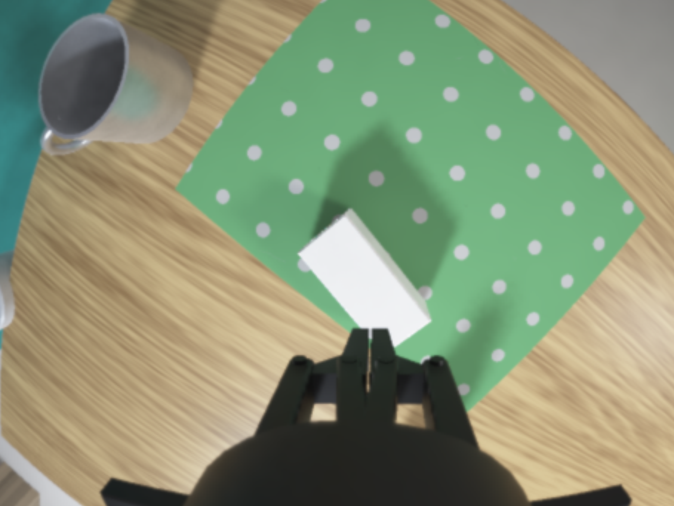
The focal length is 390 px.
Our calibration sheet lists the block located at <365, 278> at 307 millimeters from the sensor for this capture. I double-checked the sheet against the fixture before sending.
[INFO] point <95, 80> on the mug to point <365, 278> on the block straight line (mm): 329
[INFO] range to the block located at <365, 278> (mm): 307
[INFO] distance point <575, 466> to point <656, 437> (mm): 130
